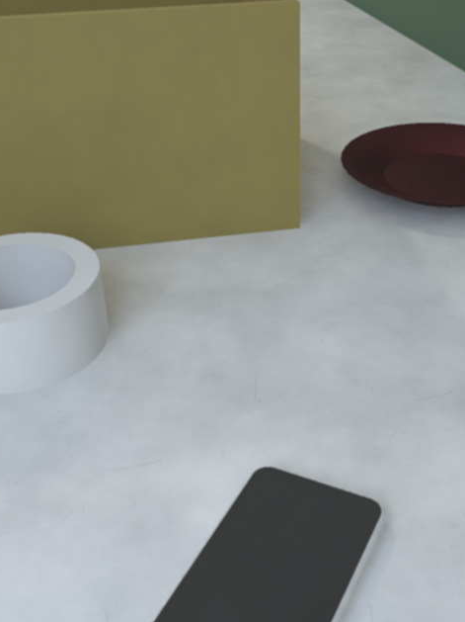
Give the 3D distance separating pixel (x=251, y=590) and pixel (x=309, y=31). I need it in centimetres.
90.4 centimeters
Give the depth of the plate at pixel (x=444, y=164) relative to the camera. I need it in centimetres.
71.5 centimeters
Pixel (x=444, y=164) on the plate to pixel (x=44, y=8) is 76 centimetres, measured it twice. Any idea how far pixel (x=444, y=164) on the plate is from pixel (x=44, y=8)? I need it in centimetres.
76 centimeters
